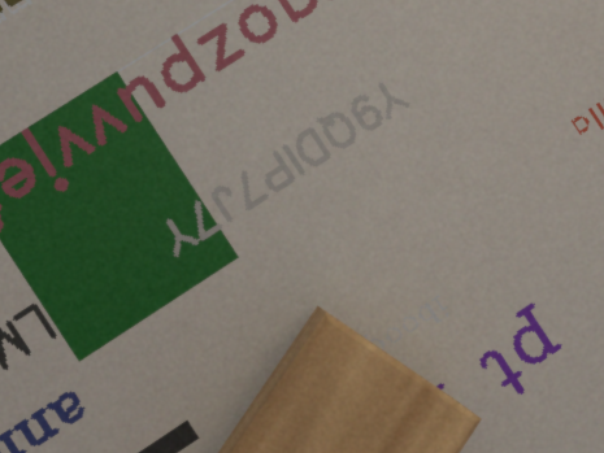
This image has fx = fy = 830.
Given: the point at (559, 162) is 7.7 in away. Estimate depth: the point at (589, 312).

7.7 in.

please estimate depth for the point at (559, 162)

7.7 in.

